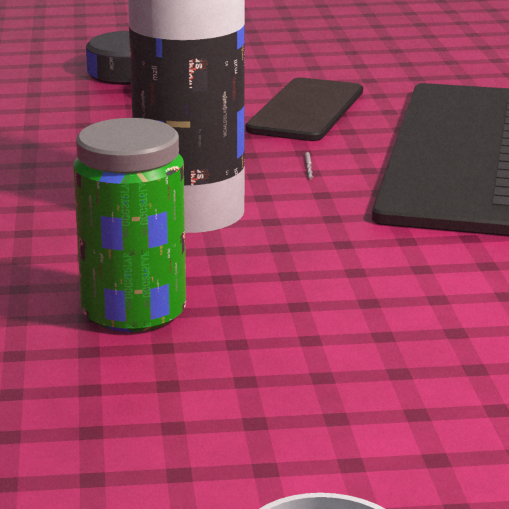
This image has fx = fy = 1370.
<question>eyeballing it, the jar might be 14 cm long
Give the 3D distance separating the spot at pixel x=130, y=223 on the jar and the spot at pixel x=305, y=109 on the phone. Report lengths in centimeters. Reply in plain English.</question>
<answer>I'd say 45.9 cm.</answer>
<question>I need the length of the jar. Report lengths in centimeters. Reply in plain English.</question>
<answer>Roughly 14.3 cm at its longest.</answer>
